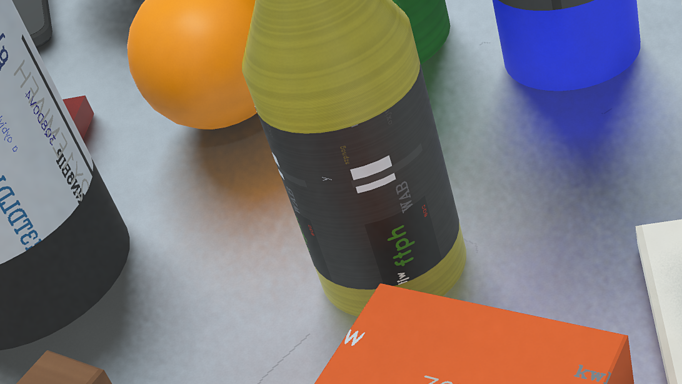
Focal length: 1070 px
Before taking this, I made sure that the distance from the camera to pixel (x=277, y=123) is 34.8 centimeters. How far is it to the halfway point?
17.4 centimeters.

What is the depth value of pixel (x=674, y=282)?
35.5 centimeters.

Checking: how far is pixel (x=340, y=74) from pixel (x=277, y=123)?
3 centimeters.

